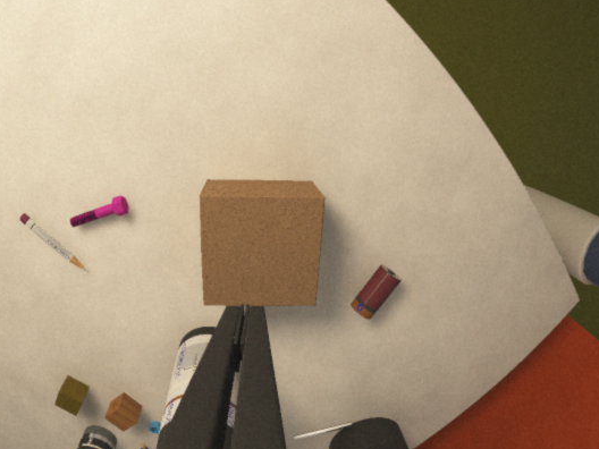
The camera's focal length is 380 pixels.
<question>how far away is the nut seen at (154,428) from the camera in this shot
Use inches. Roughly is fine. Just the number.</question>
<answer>16</answer>
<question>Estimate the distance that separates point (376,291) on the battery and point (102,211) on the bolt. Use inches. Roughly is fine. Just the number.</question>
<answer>10</answer>
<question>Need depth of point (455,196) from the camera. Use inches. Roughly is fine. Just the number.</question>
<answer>14</answer>
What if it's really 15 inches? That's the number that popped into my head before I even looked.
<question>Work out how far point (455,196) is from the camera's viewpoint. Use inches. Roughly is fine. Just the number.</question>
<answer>14</answer>
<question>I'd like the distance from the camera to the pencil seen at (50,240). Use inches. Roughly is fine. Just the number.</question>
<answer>12</answer>
